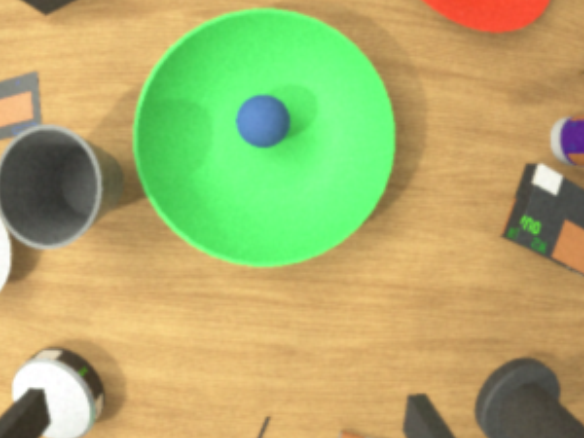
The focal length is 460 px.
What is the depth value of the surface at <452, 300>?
382 millimetres
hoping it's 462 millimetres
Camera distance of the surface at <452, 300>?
382 millimetres
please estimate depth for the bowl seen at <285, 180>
360 millimetres
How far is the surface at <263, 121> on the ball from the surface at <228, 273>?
128 millimetres
